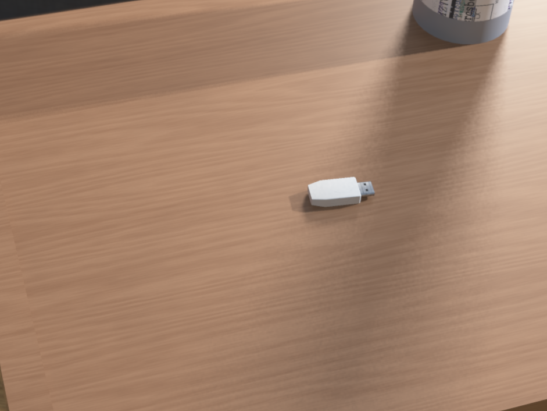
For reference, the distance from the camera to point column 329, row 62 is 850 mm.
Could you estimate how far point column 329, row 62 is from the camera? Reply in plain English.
That's 850 mm.

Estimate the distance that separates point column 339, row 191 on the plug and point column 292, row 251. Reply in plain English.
52 mm

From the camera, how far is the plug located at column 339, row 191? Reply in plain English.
The camera is 755 mm from the plug located at column 339, row 191.

